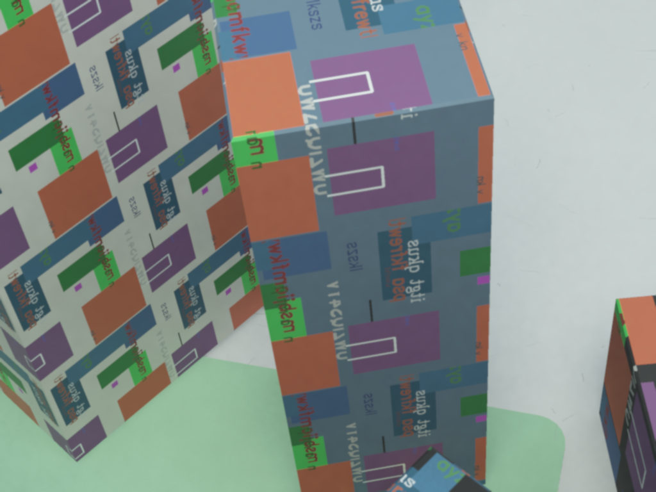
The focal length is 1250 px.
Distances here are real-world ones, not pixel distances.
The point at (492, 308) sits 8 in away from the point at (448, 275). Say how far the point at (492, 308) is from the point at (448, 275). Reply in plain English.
It's 8 in.
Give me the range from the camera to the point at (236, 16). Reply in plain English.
17.7 in.
